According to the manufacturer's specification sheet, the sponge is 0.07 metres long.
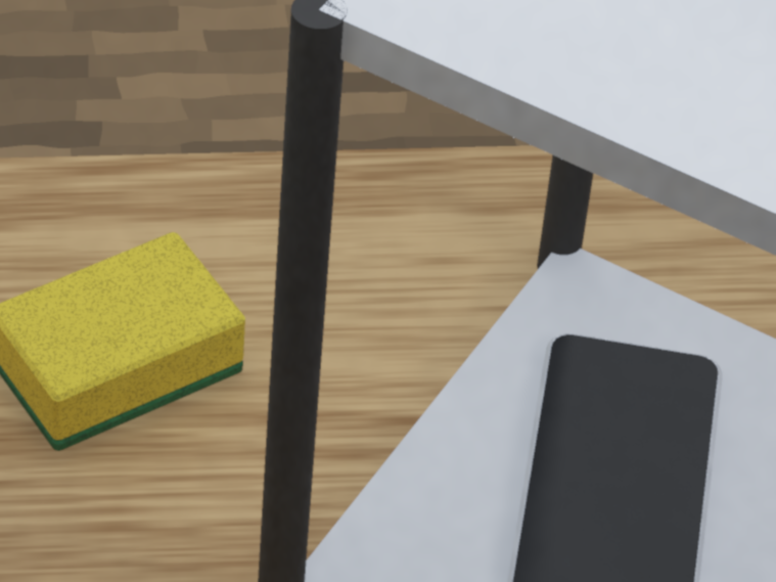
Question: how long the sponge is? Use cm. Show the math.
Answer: Physical size = 7.0 cm (as stated)
So the length is 7.0 cm.
